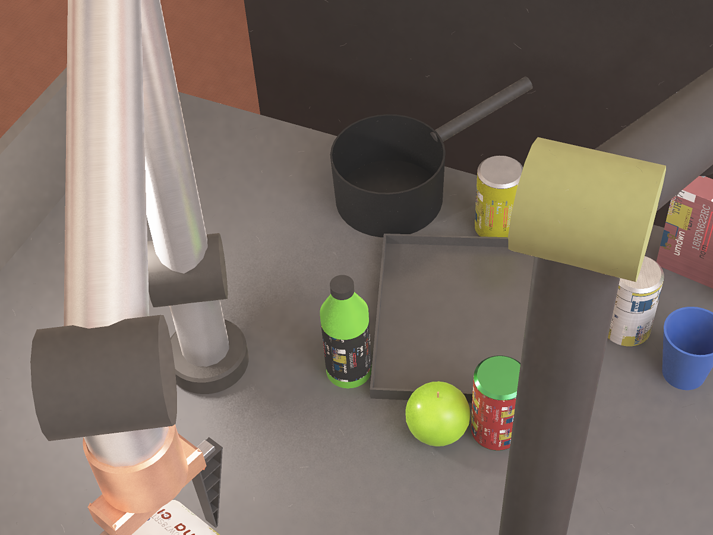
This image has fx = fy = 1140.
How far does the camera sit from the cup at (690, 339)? 1514 mm.
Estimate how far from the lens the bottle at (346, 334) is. 1441 mm.
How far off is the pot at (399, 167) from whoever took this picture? 1794 mm.
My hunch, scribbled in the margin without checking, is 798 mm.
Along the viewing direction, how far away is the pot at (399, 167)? 1794 mm.
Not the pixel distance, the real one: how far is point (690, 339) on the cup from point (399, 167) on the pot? 532 mm.
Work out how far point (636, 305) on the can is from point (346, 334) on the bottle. 380 mm.
